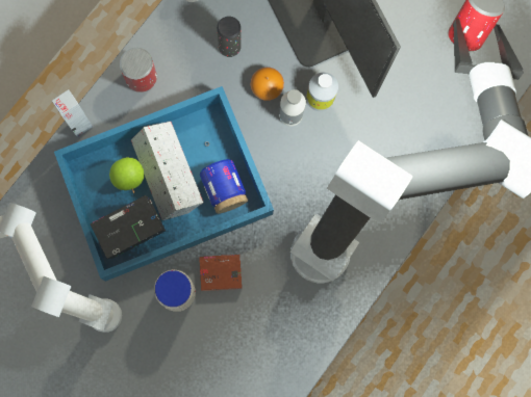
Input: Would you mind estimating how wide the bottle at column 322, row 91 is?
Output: 0.06m
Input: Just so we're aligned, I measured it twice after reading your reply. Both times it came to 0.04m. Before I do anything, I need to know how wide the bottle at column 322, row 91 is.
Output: 0.04m
